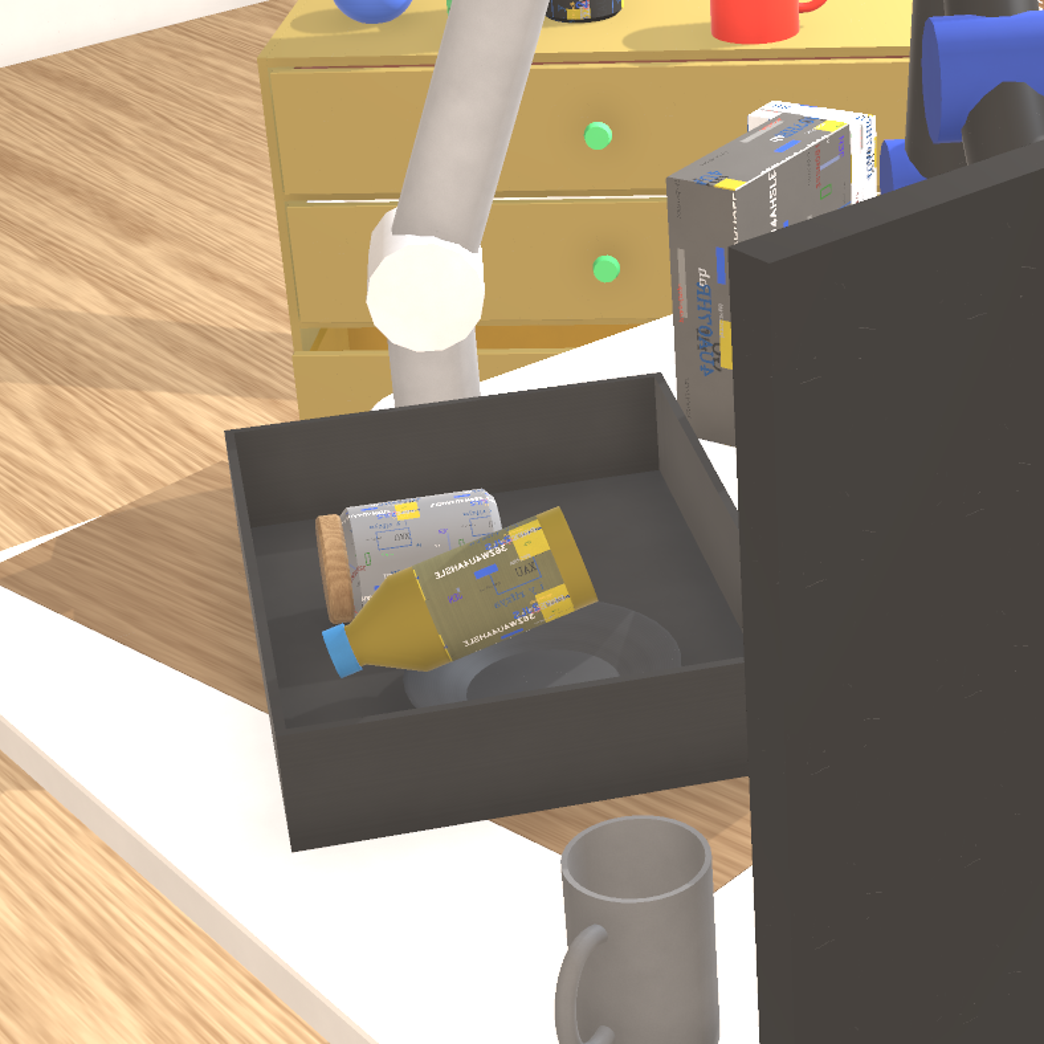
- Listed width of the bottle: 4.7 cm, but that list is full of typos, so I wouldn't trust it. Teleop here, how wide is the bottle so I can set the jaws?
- 5.9 cm
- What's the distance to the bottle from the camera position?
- 149.6 cm
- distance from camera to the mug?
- 118.6 cm
